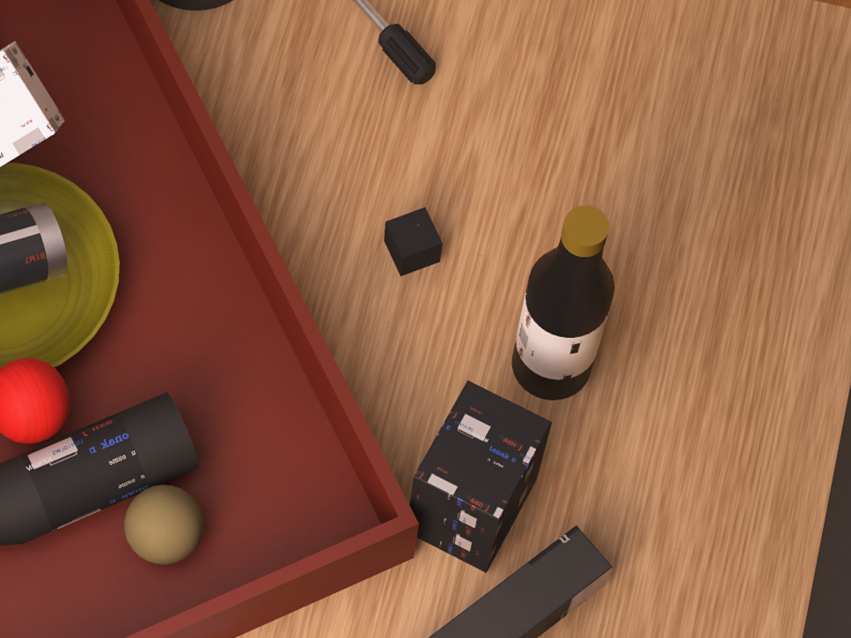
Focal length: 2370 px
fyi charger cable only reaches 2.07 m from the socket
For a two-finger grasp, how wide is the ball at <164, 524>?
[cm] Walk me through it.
Depth ≈ 167.9 cm
Opposite edges: (124, 524), (202, 524)
Size in pixels = 202 − 124 = 78 px
Actual size = depth × size in pixels / focal length = 167.9 × 78 / 2370 = 5.5 cm
